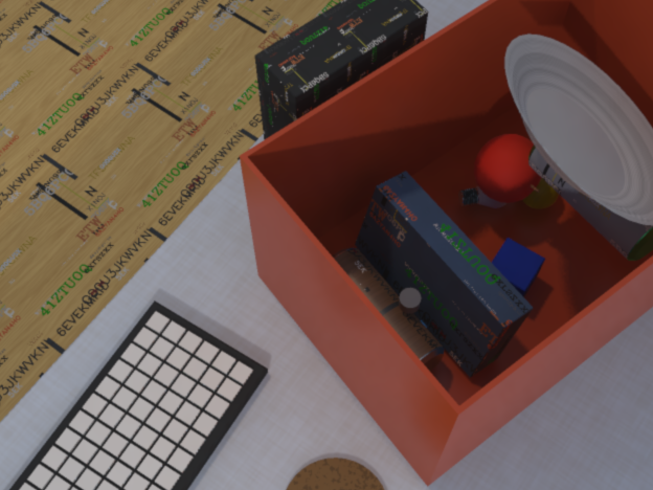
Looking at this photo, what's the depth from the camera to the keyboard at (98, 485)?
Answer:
814mm
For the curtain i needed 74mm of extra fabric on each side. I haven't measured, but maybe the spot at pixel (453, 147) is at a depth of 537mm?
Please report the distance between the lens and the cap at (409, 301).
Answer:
832mm
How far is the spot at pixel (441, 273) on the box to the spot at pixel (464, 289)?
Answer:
28mm
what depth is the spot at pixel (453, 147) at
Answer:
983mm
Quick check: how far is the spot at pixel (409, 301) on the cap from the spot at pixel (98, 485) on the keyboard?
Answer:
317mm
